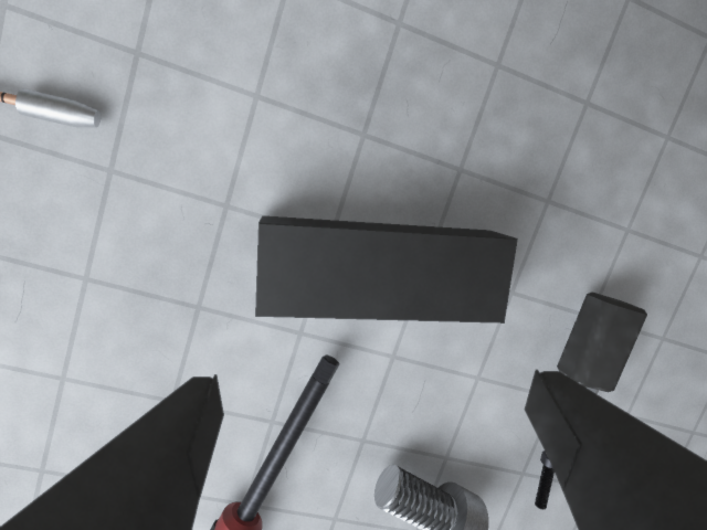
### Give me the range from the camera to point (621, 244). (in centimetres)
20.7 centimetres

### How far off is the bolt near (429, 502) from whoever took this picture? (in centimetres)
19.6 centimetres

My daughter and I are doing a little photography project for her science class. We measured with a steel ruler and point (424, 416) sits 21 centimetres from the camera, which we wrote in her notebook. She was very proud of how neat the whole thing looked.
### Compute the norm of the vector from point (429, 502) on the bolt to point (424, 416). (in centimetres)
3.7 centimetres

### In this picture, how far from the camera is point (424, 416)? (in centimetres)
21 centimetres

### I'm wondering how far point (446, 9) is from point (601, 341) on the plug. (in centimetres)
15.6 centimetres

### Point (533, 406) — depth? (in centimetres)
10.7 centimetres

